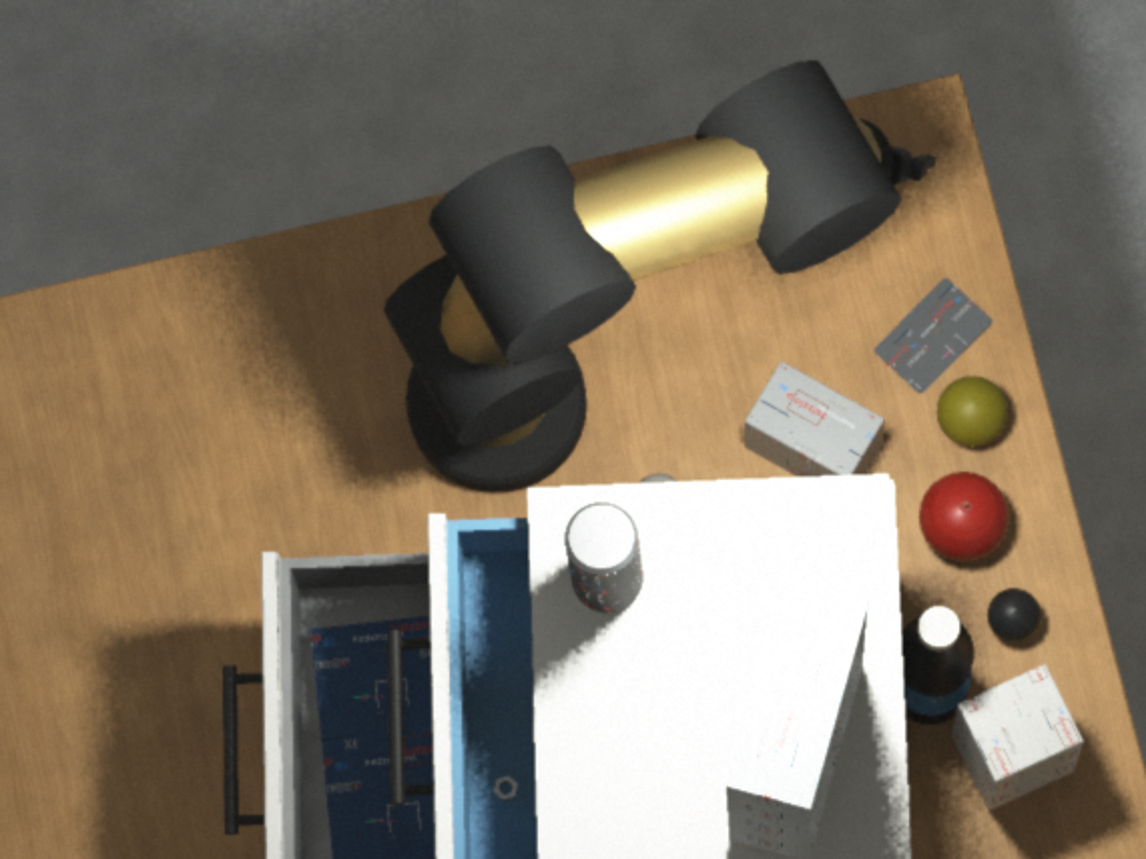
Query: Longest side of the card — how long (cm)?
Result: 8 cm
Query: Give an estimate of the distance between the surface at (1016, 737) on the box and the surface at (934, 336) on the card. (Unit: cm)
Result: 38 cm
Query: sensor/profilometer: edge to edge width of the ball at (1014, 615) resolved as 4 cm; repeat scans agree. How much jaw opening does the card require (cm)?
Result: 5 cm
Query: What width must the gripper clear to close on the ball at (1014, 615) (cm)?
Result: 4 cm
